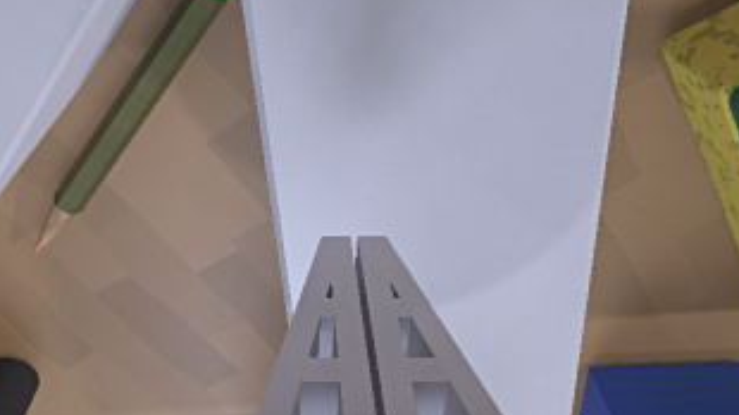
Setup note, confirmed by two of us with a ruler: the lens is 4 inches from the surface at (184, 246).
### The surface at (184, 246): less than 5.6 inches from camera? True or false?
true

